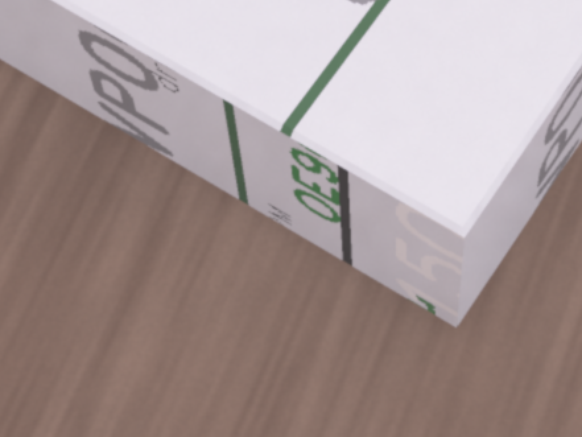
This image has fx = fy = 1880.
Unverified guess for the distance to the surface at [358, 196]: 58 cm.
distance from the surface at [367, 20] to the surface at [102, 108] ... 4.7 cm
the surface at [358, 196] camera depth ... 23.9 cm
